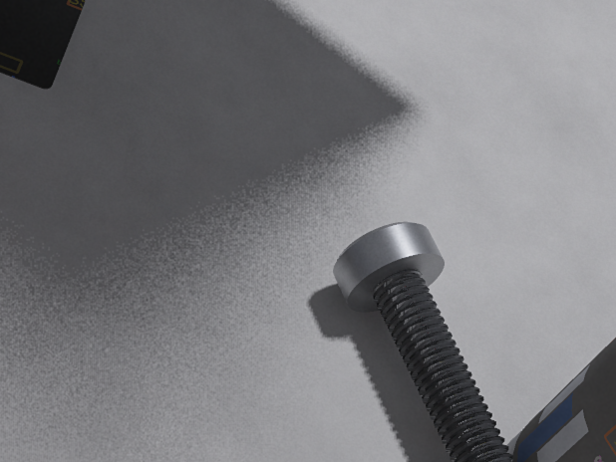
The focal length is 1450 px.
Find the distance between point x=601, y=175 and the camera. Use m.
about 0.626 metres
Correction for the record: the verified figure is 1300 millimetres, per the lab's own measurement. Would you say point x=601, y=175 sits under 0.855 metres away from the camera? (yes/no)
no
